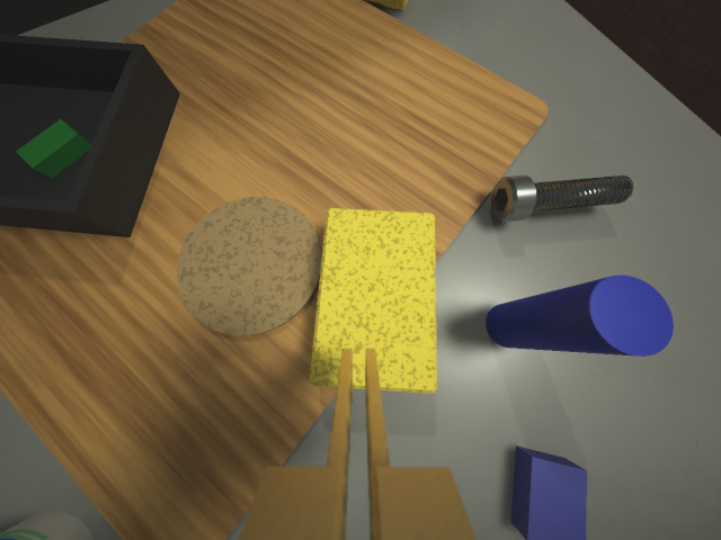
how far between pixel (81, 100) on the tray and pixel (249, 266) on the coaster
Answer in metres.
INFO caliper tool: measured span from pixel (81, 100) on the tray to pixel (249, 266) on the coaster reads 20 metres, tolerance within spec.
I think there's been a mix-up: it looks like 0.218 metres, not 20 metres.
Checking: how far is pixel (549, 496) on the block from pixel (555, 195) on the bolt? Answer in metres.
0.179 metres.
